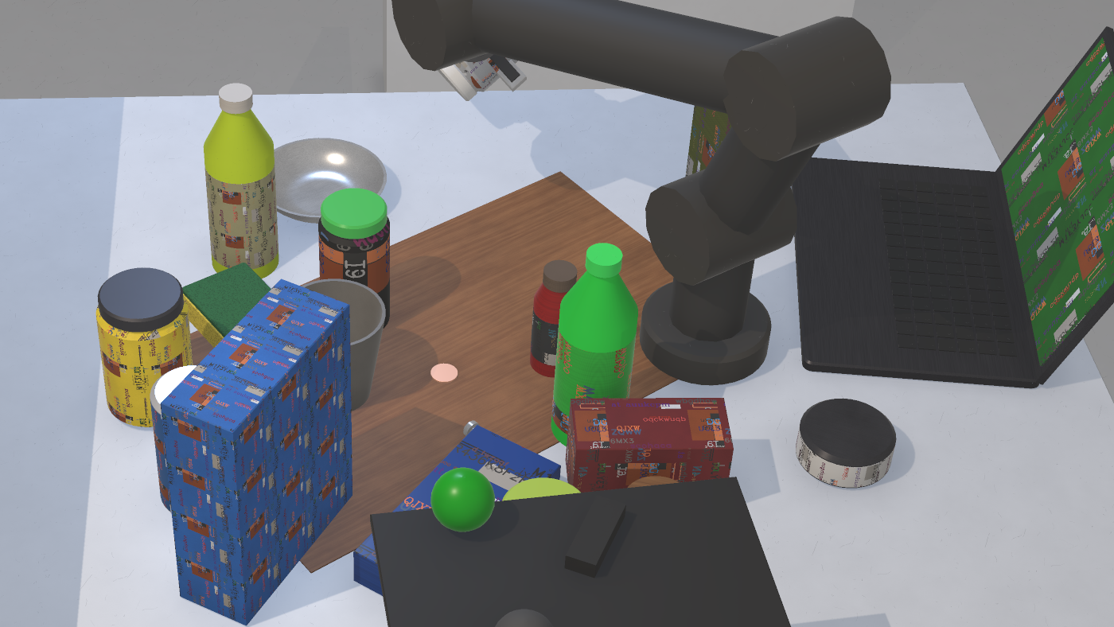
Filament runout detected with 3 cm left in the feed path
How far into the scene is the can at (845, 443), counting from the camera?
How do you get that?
Physical size ~ 8.3 cm
Edges: (798, 433), (892, 452)
Apparent size = sqrt((892 - 798)**2 + (452 - 433)**2) = 96 px
Focal length ~ 1970 px
Depth = focal length * physical size / apparent size = 1970 * 8.3 / 96 = 170.3 cm
